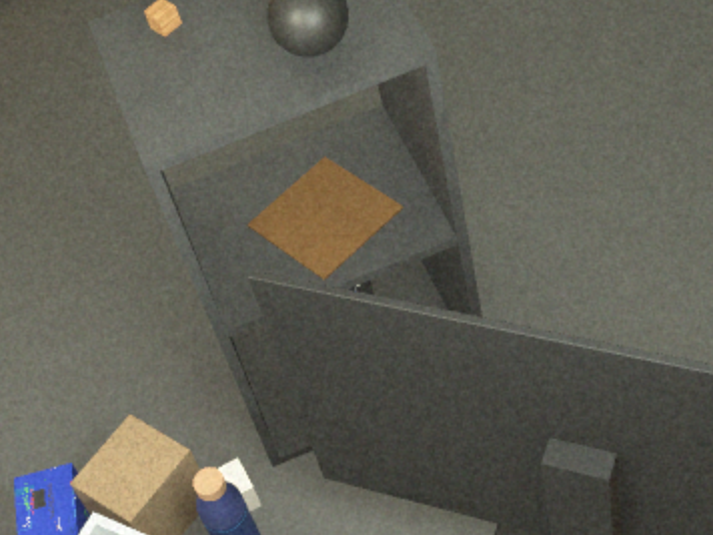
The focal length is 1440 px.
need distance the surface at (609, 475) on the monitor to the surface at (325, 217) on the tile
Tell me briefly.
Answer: My estimate is 40.1cm.
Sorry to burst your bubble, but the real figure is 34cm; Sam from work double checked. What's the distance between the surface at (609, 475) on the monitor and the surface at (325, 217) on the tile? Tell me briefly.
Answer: I get 34cm.
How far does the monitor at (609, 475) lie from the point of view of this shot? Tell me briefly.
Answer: The depth is 97.7cm.
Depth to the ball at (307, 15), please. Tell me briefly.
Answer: That's 97.4cm.
